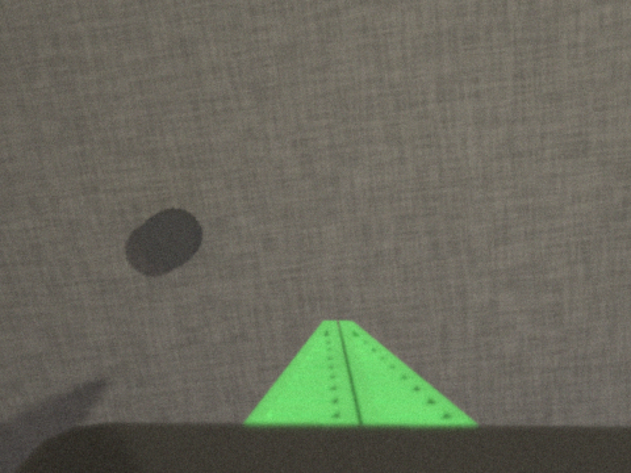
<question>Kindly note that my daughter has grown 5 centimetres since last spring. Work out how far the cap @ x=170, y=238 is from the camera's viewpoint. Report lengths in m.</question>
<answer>0.32</answer>
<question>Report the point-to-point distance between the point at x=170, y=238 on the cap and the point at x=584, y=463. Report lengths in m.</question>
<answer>0.303</answer>
